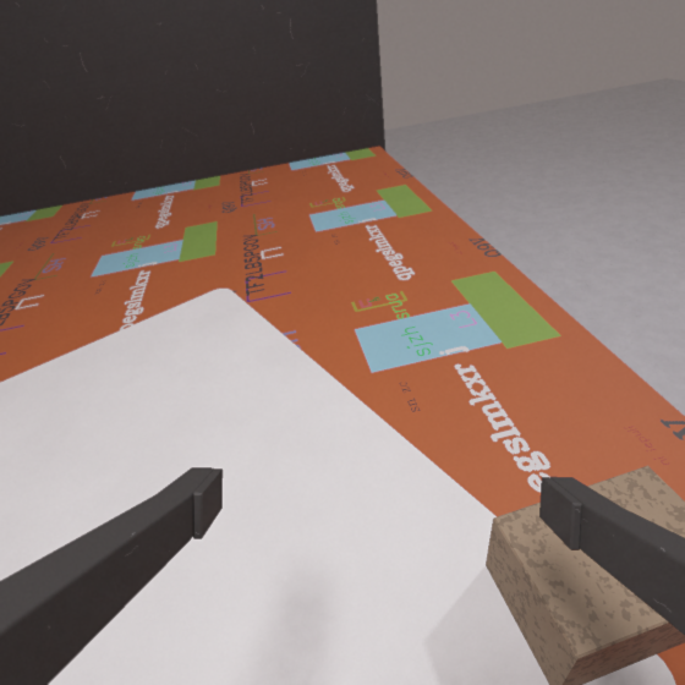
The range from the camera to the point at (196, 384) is 38.6 centimeters.
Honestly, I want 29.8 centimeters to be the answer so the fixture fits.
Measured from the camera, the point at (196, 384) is 38.6 centimeters away.
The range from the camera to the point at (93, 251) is 65.6 centimeters.
